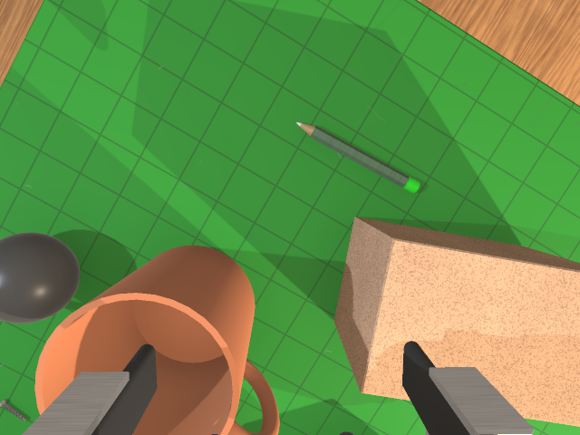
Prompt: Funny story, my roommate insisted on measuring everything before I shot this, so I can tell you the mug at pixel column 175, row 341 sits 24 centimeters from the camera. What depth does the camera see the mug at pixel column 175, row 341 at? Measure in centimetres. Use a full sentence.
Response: Measured from the camera, the mug at pixel column 175, row 341 is 24 centimeters away.

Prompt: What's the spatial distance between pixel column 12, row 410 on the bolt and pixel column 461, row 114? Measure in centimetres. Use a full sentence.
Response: In the real scene, pixel column 12, row 410 on the bolt and pixel column 461, row 114 are separated by 33.4 centimeters, point to point.

